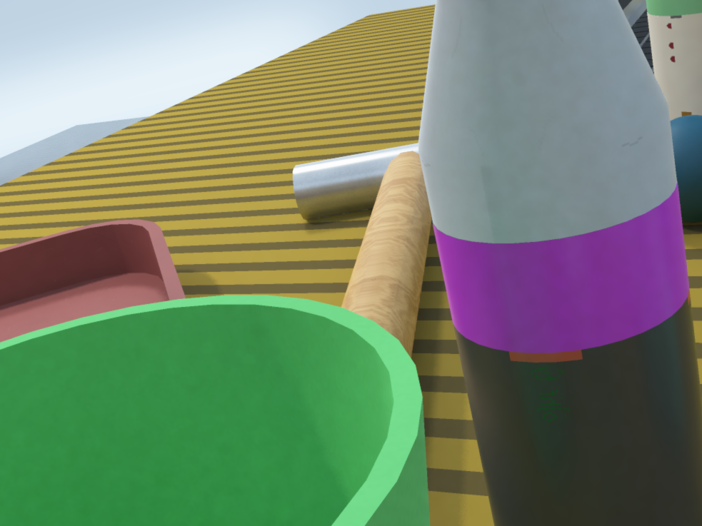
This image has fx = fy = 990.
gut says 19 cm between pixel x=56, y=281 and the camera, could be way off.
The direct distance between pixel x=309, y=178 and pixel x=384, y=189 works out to 6.2 cm.
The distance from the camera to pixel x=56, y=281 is 45.7 cm.
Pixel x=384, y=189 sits 41.7 cm from the camera.
